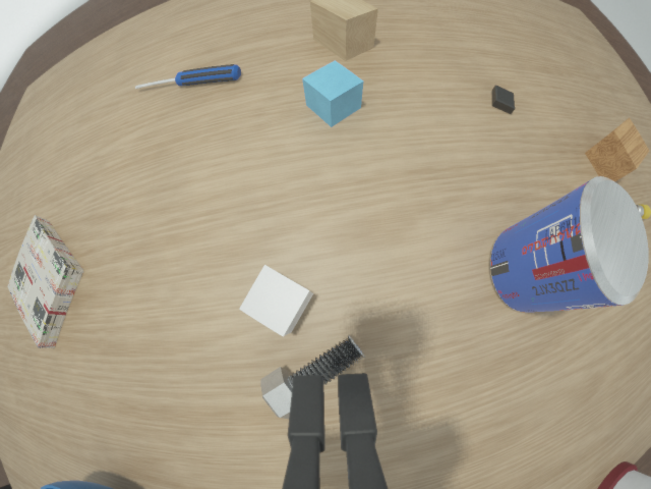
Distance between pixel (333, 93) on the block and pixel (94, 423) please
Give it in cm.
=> 38.6cm
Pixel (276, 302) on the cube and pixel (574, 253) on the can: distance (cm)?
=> 17.3cm
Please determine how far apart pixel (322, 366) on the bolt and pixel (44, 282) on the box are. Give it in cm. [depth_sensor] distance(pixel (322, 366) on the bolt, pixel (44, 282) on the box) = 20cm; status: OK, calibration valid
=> 20cm
